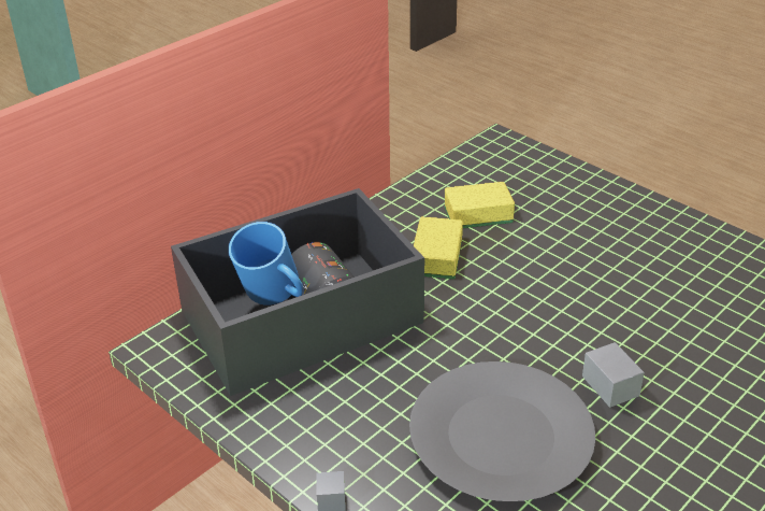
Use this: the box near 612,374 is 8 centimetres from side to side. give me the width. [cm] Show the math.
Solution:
Real size ≈ 8.0 cm (as stated)
So the width is 8.0 cm.
